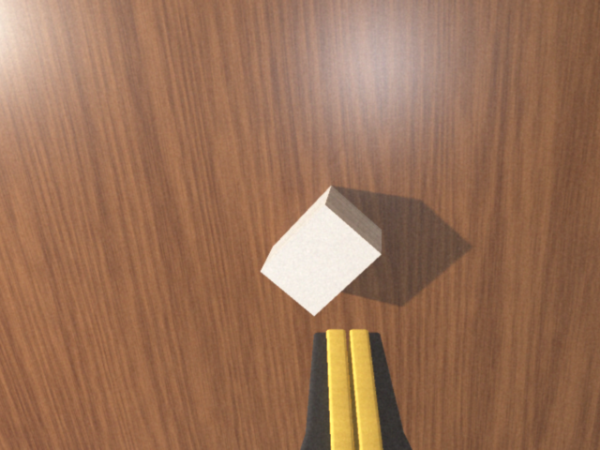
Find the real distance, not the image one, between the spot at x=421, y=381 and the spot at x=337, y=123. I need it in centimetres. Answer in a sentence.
They're about 11.4 centimeters apart.
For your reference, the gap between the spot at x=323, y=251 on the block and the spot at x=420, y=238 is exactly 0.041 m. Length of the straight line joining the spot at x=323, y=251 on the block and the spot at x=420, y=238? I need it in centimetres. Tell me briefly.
Straight line: 4.1 centimeters.
